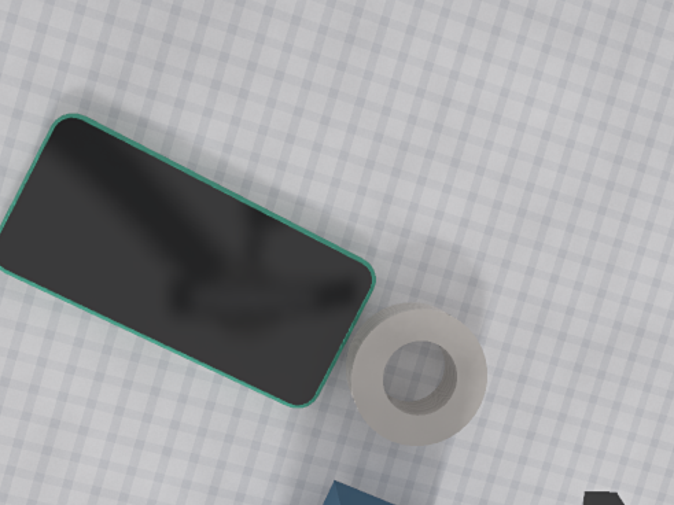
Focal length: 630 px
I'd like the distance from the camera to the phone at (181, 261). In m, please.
Estimated at 0.262 m.

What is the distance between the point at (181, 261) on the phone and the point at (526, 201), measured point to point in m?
Roughly 0.154 m in a straight line.

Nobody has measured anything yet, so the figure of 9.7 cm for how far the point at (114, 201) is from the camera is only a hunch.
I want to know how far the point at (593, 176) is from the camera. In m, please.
Estimated at 0.288 m.

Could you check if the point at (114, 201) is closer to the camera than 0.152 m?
no

